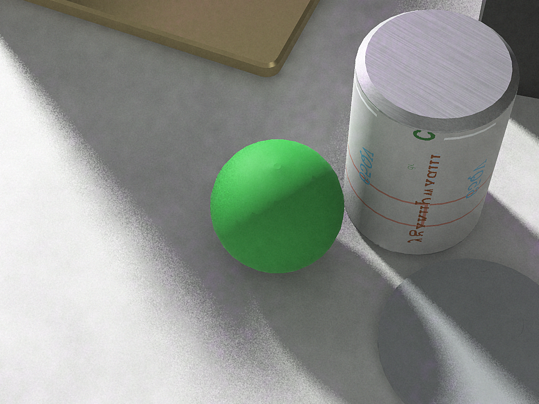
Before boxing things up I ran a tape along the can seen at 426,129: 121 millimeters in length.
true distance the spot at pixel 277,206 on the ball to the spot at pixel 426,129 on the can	76 millimeters
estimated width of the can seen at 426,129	69 millimeters
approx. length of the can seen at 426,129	121 millimeters
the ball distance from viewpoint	452 millimeters
